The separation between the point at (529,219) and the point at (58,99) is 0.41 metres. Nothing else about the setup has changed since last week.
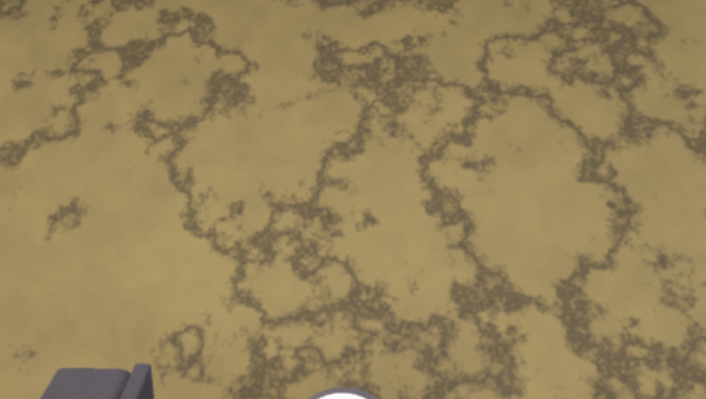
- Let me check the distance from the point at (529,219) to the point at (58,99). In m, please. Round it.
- 0.41 metres
